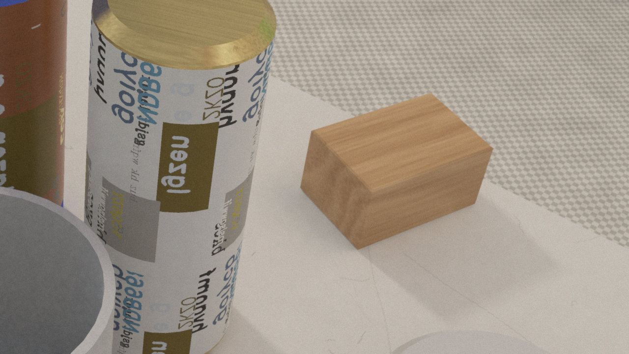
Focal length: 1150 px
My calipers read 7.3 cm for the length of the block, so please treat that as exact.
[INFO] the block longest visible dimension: 7.3 cm
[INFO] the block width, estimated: 5 cm
